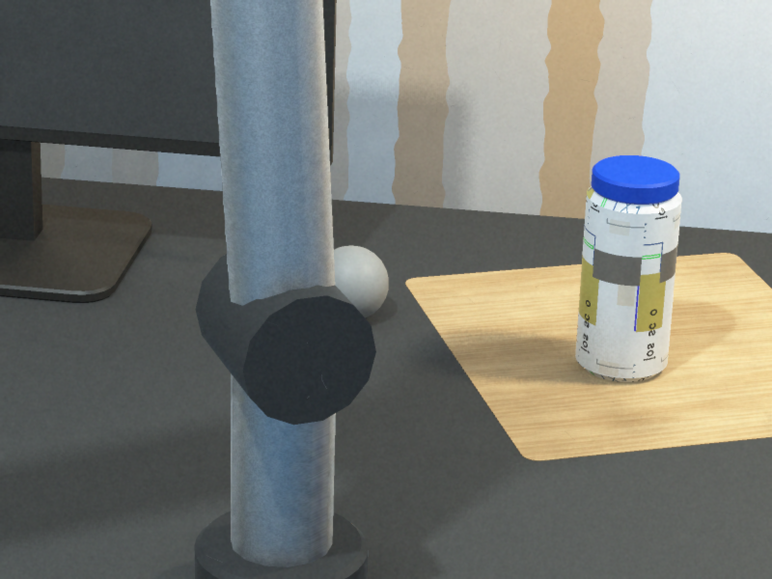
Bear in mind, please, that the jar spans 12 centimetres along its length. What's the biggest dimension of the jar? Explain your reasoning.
Physical size ≈ 12.0 cm (as stated)
No estimate is needed, so the answer is 12.0 cm.
